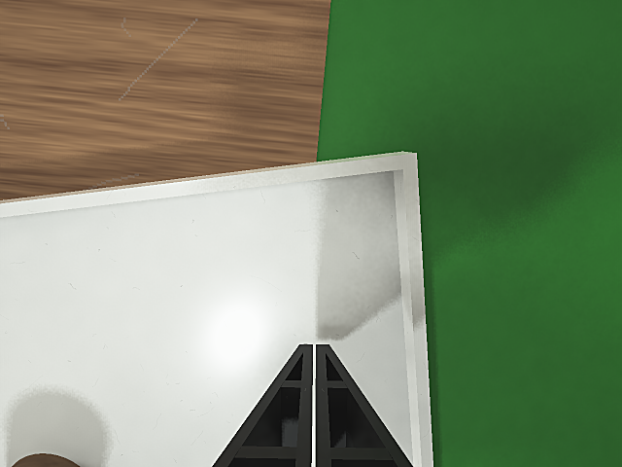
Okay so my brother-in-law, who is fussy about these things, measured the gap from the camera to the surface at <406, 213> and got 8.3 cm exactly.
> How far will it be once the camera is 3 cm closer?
It works out to 5.3 cm.
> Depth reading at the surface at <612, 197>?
That's 9.6 cm.
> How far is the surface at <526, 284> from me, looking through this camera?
10.2 cm from the camera.
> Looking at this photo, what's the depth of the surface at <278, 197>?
It's 9.5 cm away.
